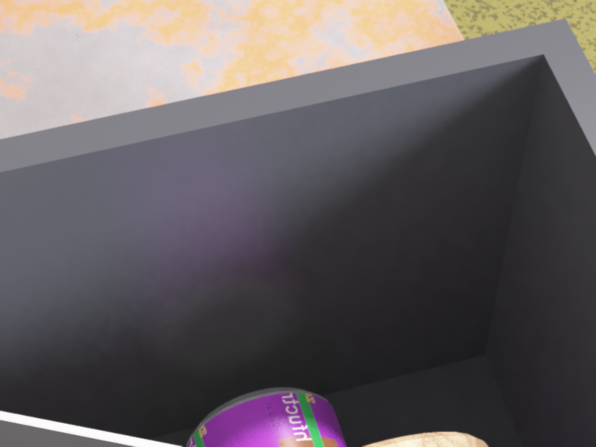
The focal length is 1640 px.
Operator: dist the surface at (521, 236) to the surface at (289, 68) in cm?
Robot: 19.4 centimetres
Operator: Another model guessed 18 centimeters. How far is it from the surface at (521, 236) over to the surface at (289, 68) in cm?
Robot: 19.4 centimetres
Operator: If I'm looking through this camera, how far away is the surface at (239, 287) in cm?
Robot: 53.2 centimetres
